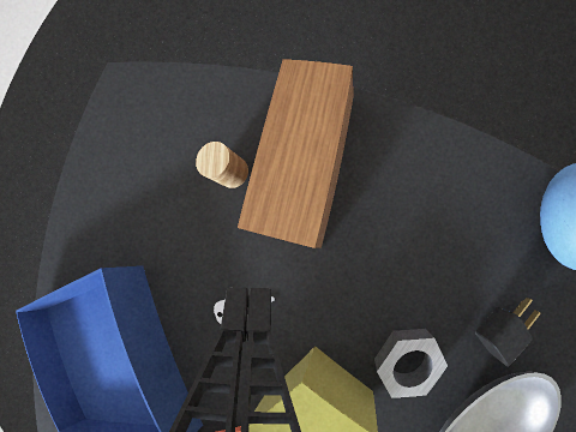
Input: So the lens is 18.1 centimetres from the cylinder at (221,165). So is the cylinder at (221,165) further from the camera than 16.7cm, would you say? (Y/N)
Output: Y.
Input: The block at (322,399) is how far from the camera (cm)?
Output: 13cm.
